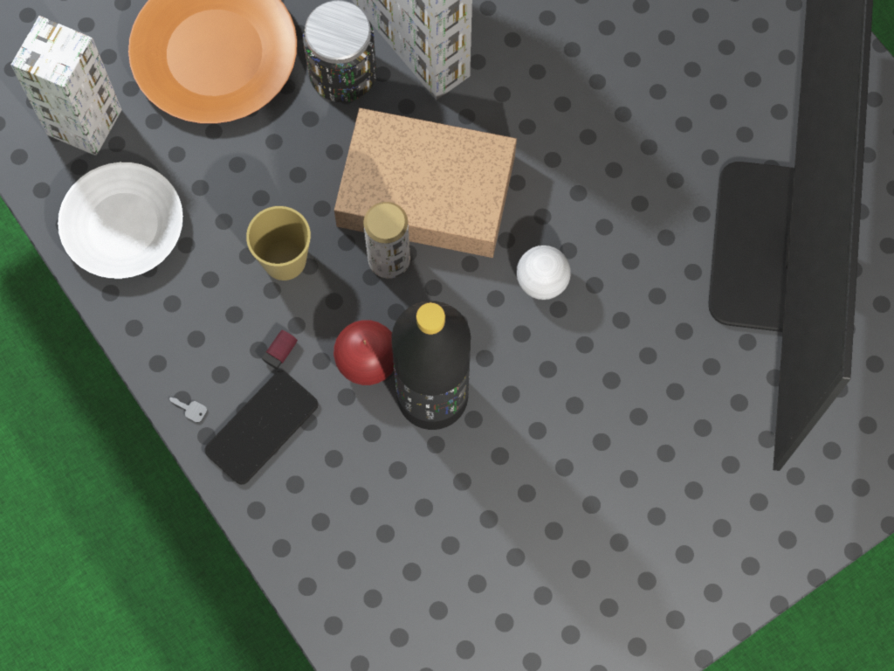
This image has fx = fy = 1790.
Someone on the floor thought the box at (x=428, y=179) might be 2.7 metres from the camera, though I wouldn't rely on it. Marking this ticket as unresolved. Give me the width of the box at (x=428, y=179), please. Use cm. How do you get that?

Depth ≈ 222.2 cm
Endpoints: (345, 166), (504, 198)
Size in pixels = sqrt((504 - 345)^2 + (198 - 166)^2) = 162 px
True size = depth * size in pixels / focal length = 222.2 * 162 / 1790 = 20.1 cm
